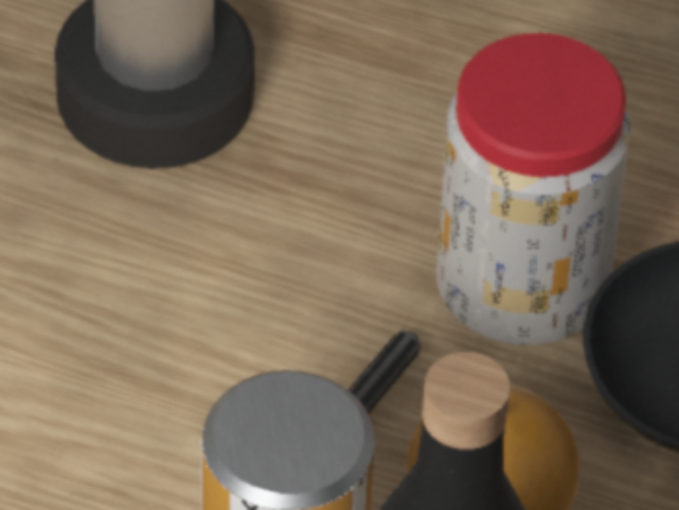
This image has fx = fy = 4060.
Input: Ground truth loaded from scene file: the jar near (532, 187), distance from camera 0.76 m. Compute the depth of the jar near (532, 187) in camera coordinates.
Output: 0.76 m
